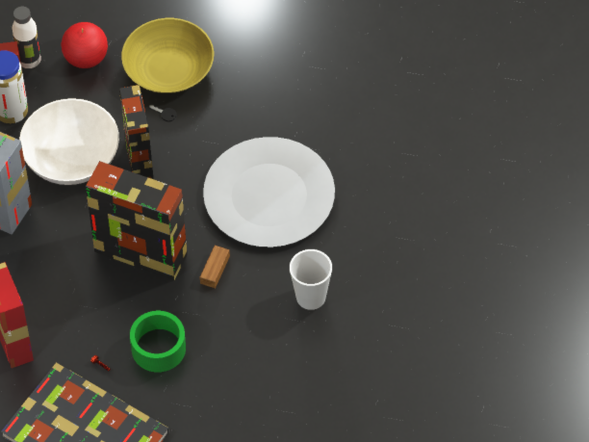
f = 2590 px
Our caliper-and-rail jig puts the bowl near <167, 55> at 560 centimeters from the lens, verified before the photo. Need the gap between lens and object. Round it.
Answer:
560 centimeters.
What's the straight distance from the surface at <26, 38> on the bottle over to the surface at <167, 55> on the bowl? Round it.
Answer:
About 31 centimeters.
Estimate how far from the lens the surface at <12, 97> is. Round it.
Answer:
About 543 centimeters.
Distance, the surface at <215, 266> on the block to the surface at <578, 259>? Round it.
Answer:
About 75 centimeters.
